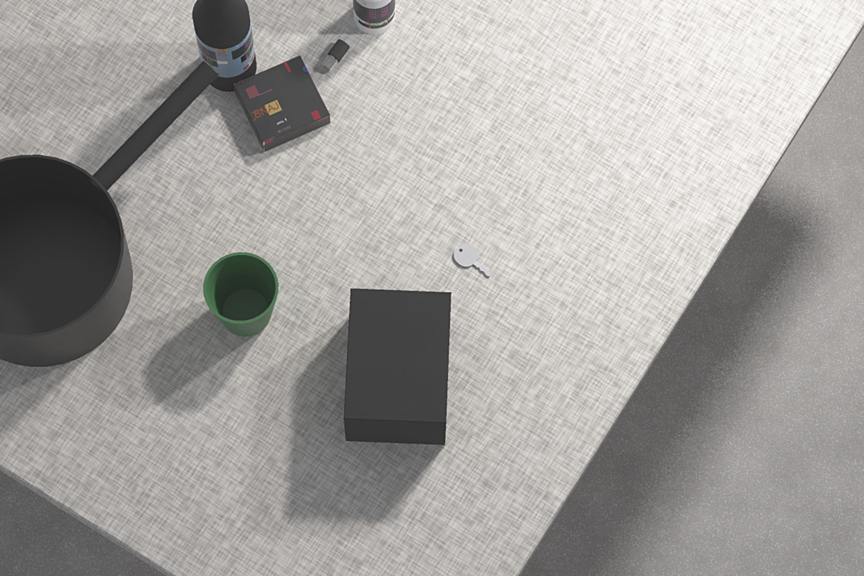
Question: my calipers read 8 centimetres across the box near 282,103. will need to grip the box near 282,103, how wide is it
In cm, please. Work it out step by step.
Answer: True span ~ 8.0 cm, as given
There's nothing to calculate: the width is 8.0 cm.
